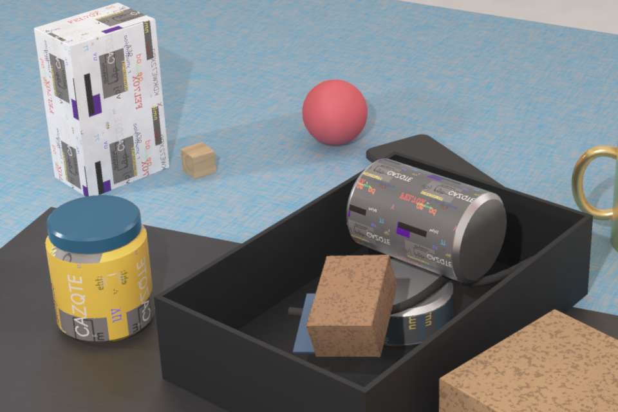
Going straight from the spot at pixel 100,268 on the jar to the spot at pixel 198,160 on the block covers 299 millimetres.
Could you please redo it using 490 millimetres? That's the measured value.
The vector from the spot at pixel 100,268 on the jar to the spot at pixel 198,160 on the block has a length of 490 millimetres.
